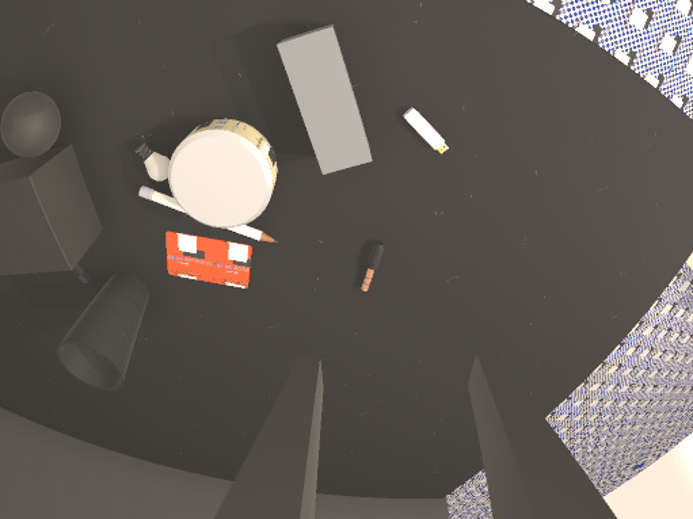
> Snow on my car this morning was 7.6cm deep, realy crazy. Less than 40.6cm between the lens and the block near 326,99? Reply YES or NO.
YES
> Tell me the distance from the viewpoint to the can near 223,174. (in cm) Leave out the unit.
28.4
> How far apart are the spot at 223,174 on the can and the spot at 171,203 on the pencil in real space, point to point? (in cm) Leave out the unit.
7.6
